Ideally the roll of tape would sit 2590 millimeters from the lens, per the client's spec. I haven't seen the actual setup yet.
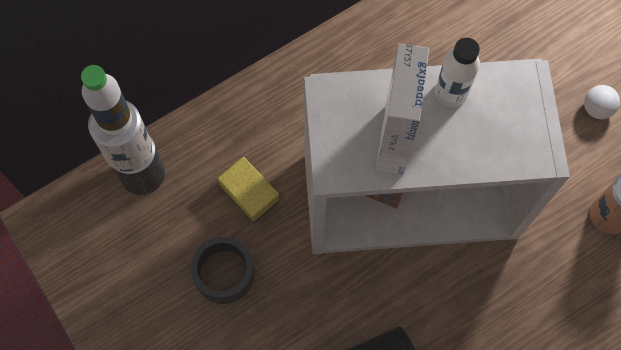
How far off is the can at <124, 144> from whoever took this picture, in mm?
1240 millimeters
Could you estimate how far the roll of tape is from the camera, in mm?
1385 millimeters
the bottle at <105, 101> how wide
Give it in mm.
47 millimeters
